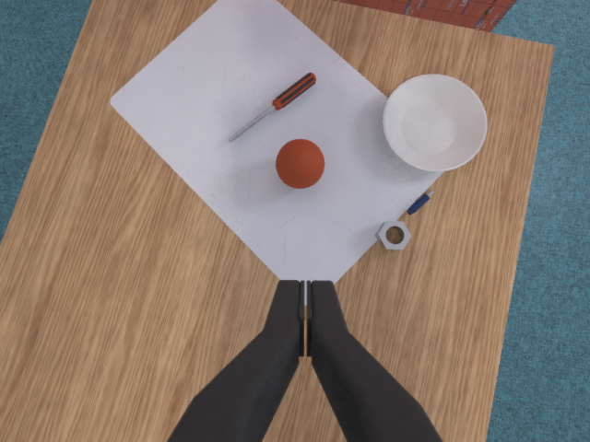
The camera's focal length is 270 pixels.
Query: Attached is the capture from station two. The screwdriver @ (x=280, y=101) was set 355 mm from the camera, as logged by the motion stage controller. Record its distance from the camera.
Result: 355 mm
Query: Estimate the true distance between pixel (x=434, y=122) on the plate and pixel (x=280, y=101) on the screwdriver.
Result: About 202 mm
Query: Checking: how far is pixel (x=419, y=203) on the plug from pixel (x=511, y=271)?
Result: About 138 mm
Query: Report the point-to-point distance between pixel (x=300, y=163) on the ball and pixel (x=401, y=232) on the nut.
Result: About 150 mm
